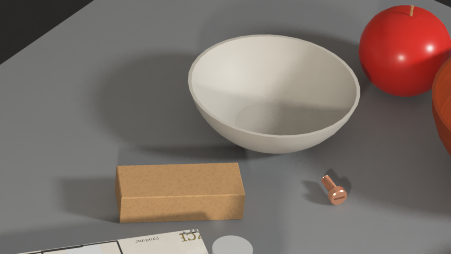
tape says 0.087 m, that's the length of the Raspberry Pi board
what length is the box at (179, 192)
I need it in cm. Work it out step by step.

Distance from the camera: about 166.6 cm
Endpoints: (115, 194), (244, 190)
Size in the image = sqrt((244 - 115)^2 + (194 - 190)^2) = 129 px
Focal length: about 2040 px
Actual size = distance from the camera * size in the image / focal length = 166.6 * 129 / 2040 = 10.5 cm
